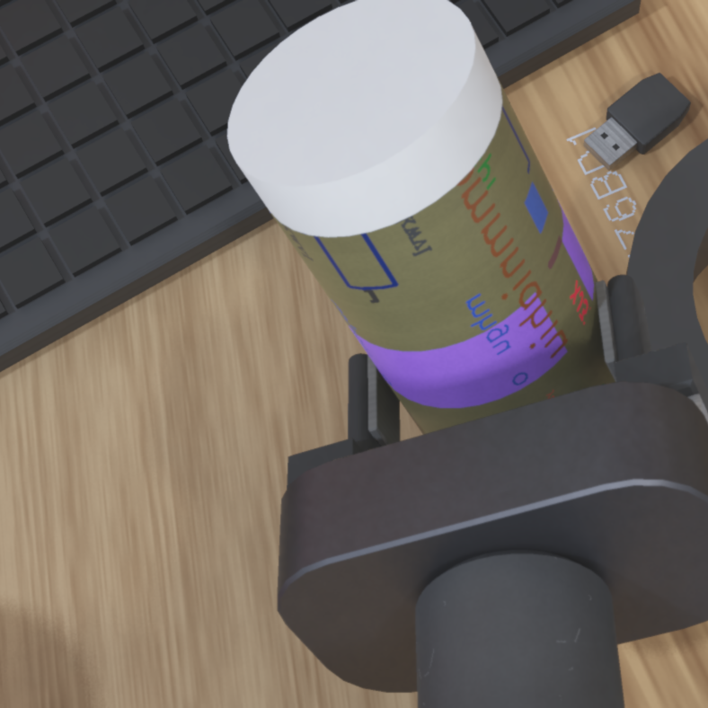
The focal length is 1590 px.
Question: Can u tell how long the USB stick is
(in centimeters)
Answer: Approx. 3.4cm.

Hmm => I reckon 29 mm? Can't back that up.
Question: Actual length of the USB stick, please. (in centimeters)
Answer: Approx. 3.4cm.

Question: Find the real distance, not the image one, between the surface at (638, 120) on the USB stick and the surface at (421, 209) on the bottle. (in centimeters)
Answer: Approx. 19.7cm.

